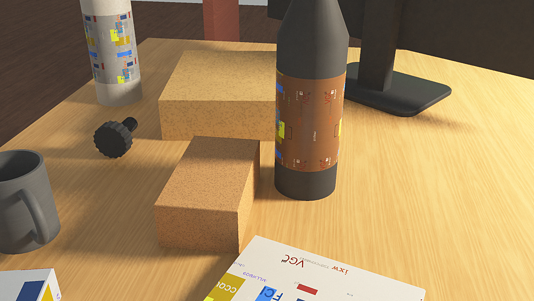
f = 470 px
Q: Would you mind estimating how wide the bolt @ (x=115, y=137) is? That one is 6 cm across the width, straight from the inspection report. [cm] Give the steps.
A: Real span ≈ 6.0 cm (your figure)
Answer: 6.0 cm
